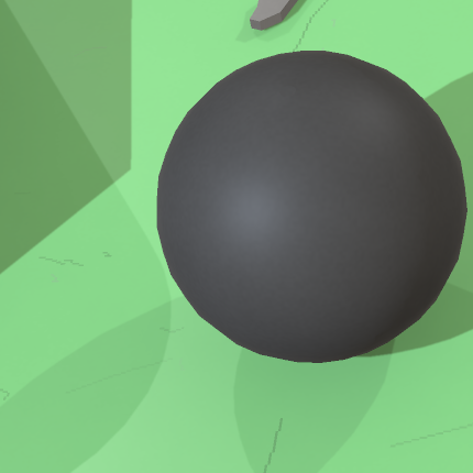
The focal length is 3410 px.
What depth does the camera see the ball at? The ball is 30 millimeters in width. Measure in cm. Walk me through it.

True span ≈ 3.0 cm (from the question)
Endpoints: (171, 276), (449, 137)
Span in the image = √((449 - 171)² + (276 - 137)²) = 311 px
Distance = focal length × true span / span in the image = 3410 × 3.0 / 311 = 32.9 cm
